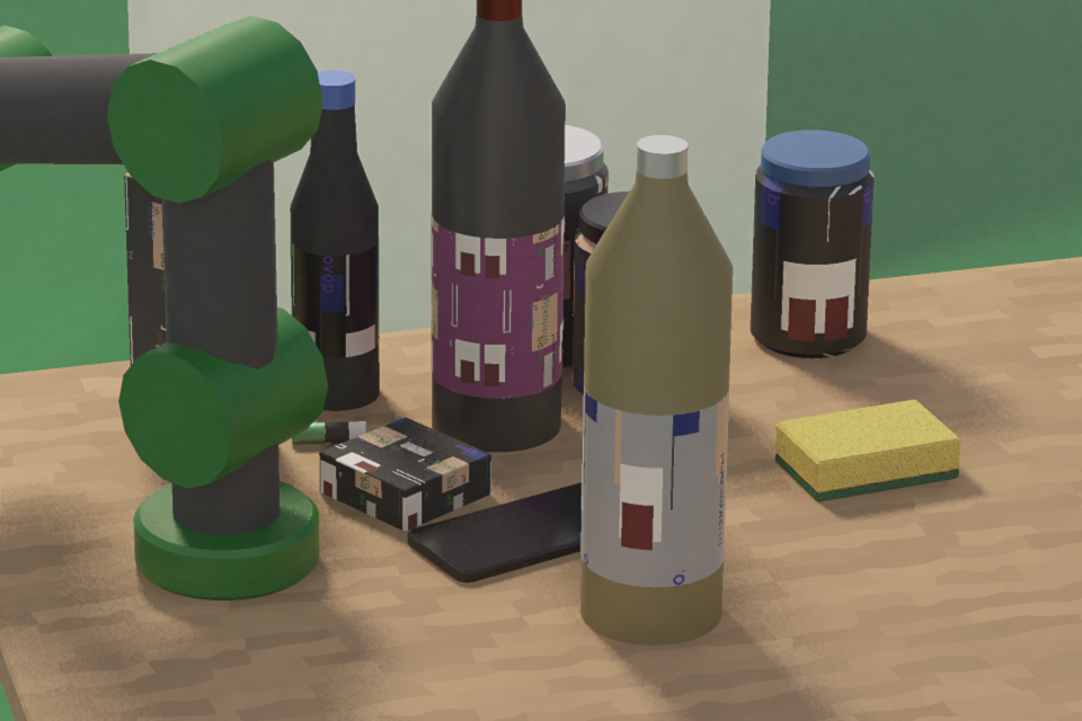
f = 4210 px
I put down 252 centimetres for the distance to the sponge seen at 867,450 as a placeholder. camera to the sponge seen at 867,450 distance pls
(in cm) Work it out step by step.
Physical size ~ 11.9 cm
Edge pixels: (778, 465), (956, 436)
Apparent size = sqrt((956 - 778)**2 + (465 - 436)**2) = 180 px
Depth = focal length * physical size / apparent size = 4210 * 11.9 / 180 = 278.3 cm
